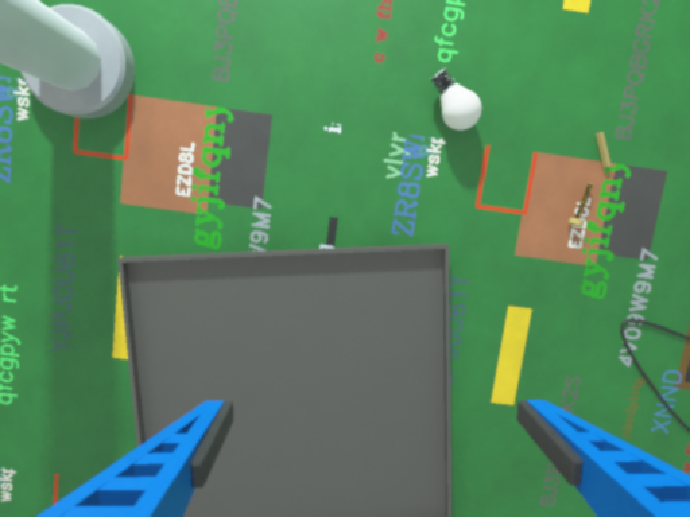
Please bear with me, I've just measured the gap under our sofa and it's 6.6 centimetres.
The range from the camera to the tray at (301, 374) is 42.1 centimetres.
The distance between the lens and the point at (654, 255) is 41.7 centimetres.
